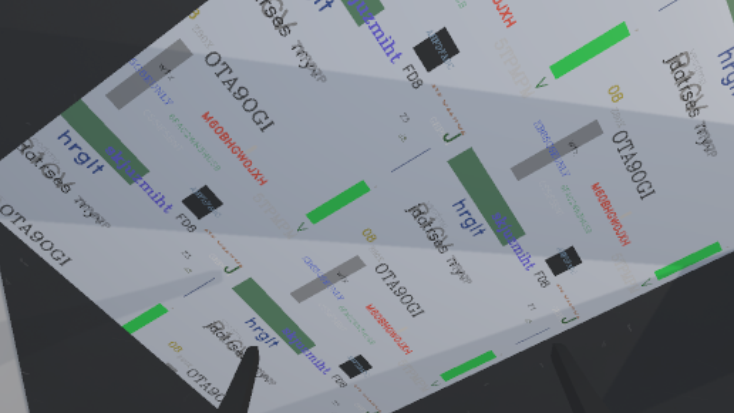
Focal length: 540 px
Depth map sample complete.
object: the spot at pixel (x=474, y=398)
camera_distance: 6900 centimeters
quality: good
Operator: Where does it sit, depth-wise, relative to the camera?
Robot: That 6900 centimeters doesn't fit this picture. I'd estimate 28.5 centimeters.
